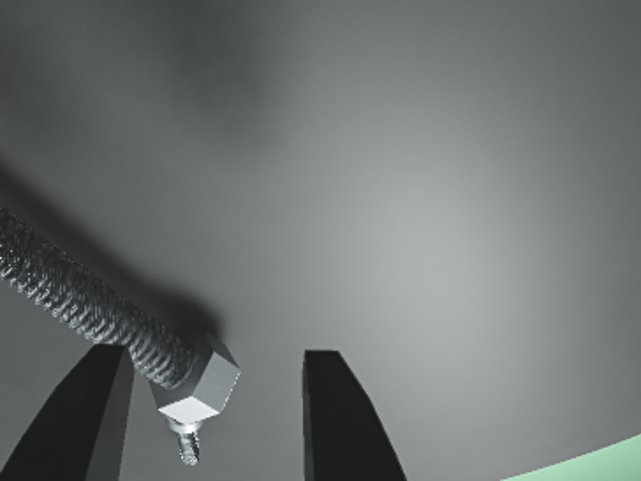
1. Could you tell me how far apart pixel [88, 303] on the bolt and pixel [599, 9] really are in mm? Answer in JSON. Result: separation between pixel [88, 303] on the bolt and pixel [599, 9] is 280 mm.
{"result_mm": 280}
